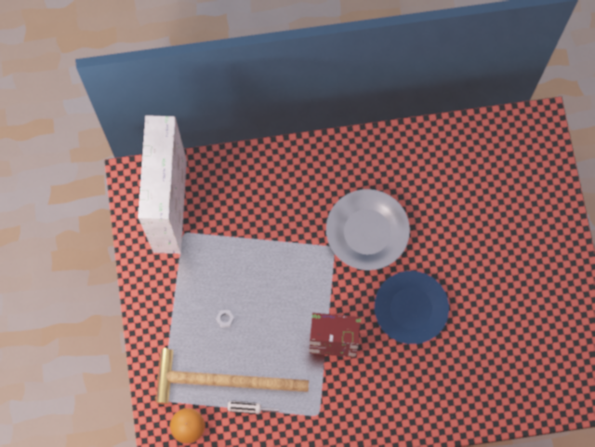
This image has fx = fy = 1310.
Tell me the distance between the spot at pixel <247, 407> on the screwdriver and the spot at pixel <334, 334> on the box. 0.25 m
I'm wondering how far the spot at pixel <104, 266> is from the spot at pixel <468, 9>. 1.25 m
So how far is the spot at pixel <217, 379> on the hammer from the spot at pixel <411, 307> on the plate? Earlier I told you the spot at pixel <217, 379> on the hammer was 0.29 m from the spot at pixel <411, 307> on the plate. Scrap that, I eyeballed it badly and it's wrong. 0.43 m
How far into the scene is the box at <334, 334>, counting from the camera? 2.55 m
